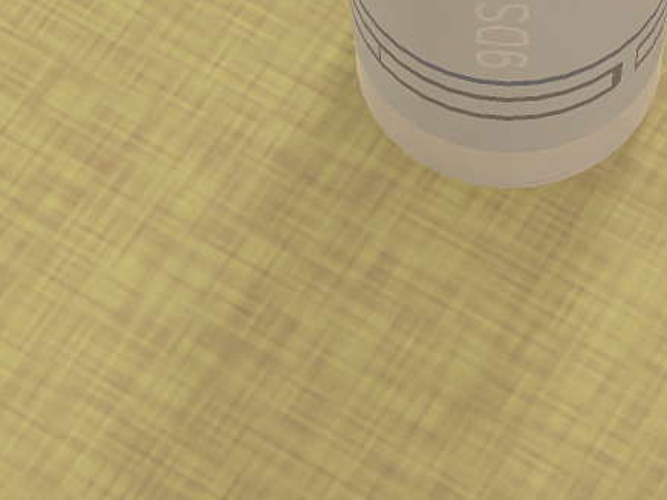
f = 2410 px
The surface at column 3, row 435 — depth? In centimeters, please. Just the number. 44.6
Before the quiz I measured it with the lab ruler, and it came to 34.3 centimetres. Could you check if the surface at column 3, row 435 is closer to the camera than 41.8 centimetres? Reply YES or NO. YES
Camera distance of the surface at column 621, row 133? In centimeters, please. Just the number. 35.3
